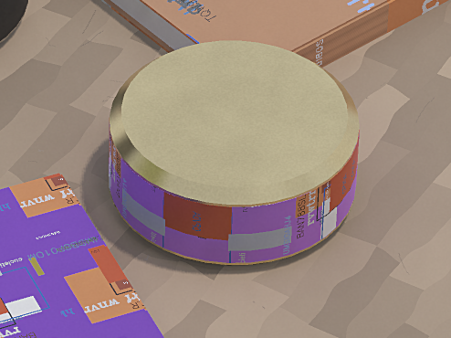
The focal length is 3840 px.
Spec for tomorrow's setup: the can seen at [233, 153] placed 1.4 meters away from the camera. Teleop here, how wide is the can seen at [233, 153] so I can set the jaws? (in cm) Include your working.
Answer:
Distance ≈ 129.5 cm
Edges: (109, 153), (357, 153)
Size in pixels = 357 - 109 = 248 px
Real size = distance × size in pixels / focal length = 129.5 × 248 / 3840 = 8.4 cm
